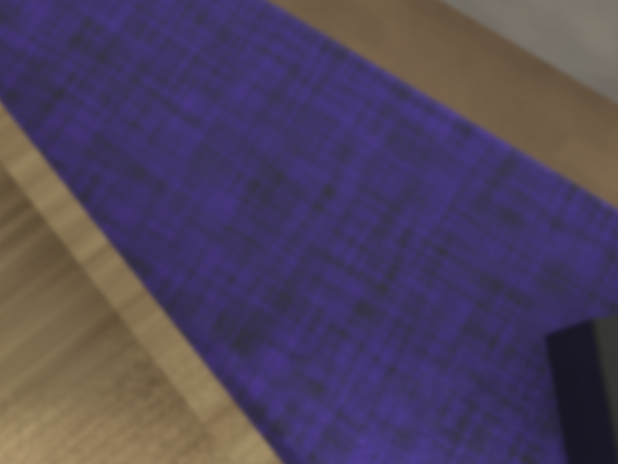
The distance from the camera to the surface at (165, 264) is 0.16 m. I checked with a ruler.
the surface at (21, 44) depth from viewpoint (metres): 0.165
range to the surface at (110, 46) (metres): 0.166
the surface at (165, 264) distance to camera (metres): 0.16
